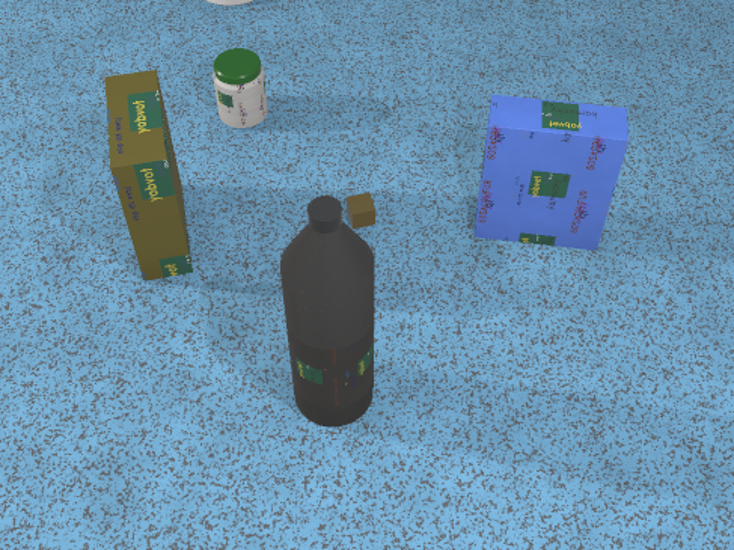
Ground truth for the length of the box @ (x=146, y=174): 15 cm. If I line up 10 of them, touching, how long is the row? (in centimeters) 150 cm
